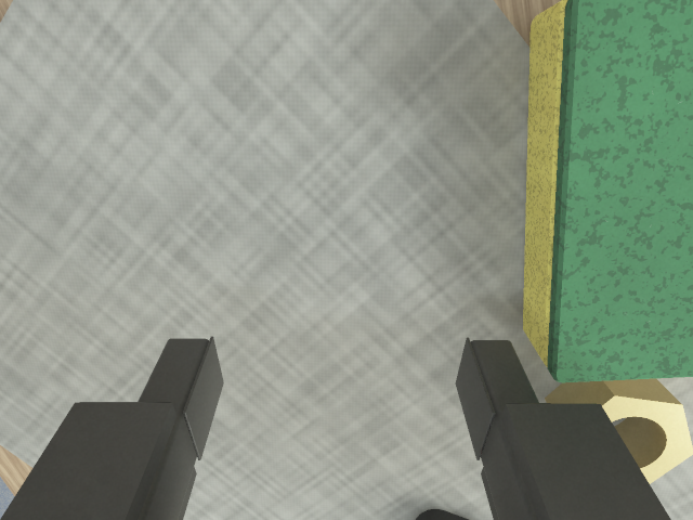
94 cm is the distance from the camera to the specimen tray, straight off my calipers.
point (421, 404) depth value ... 17.2 cm
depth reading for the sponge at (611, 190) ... 10.6 cm
